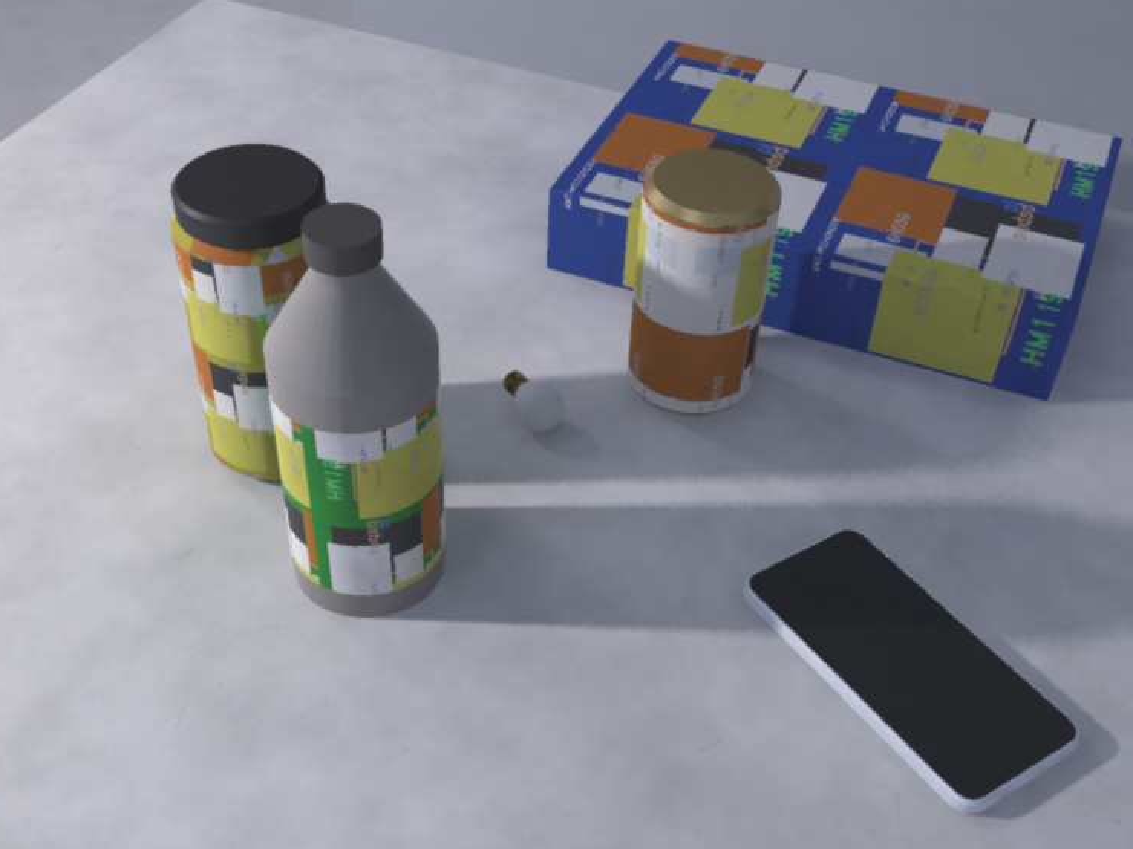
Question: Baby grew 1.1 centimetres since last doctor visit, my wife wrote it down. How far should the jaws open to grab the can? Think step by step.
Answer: Depth ~ 69.3 cm
Opposite edges: (636, 274), (765, 289)
Apparent span = sqrt((765 - 636)**2 + (289 - 274)**2) = 130 px
Focal length ~ 1420 px
True span = depth * apparent span / focal length = 69.3 * 130 / 1420 = 6.3 cm
